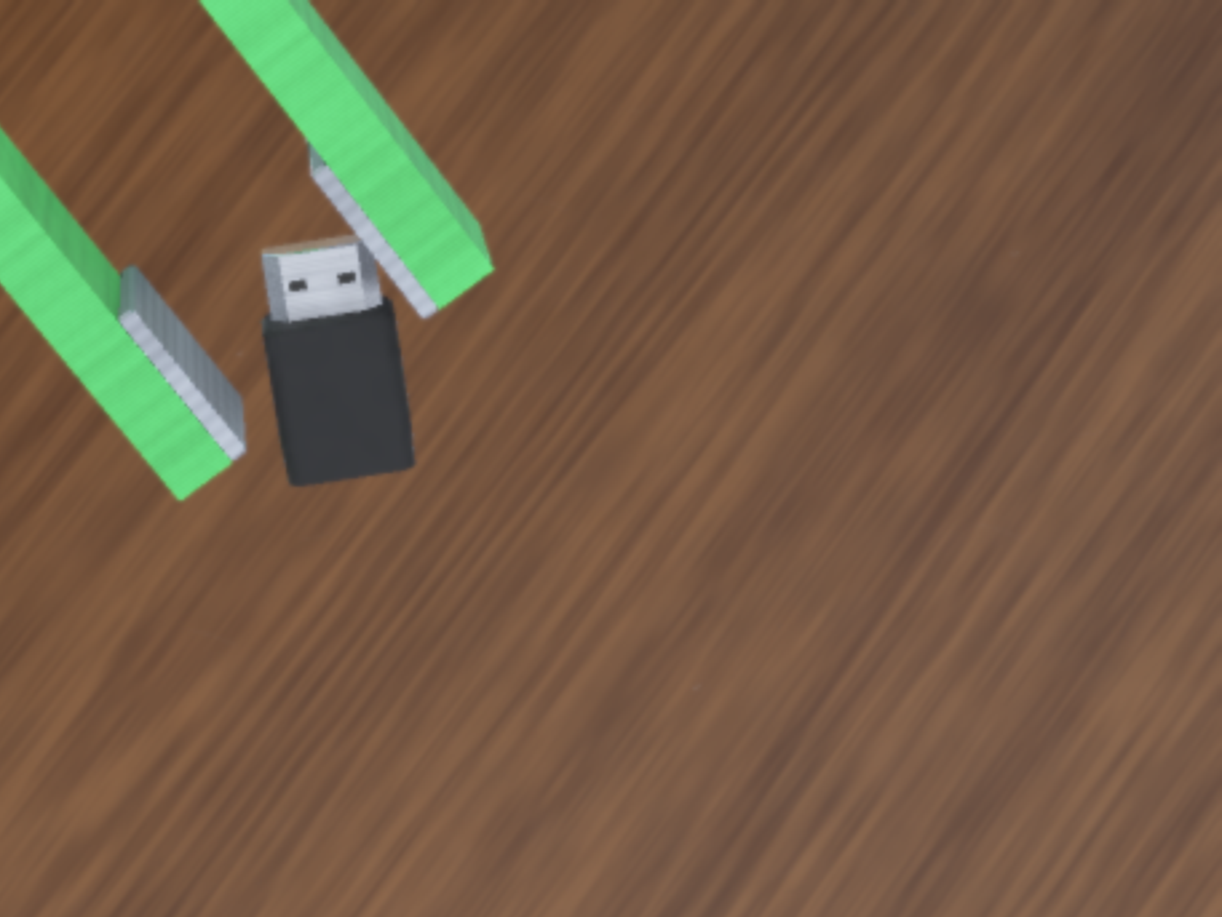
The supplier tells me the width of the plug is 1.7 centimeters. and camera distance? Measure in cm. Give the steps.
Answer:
Real size = 1.7 cm (from the question)
Opposite edges: (268, 369), (400, 349)
Size in the image = √((400 - 268)² + (369 - 349)²) = 134 px
Focal length ≈ 3880 px
Distance = focal length × real size / size in the image = 3880 × 1.7 / 134 = 49.2 cm
